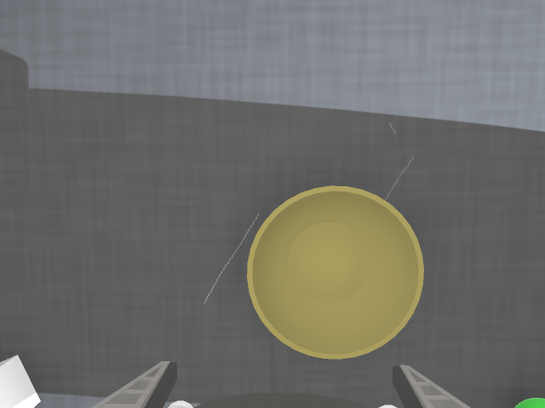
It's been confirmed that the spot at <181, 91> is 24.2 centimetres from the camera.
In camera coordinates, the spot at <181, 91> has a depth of 24.2 centimetres.
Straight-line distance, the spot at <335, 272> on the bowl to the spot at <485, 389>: 12.9 centimetres.
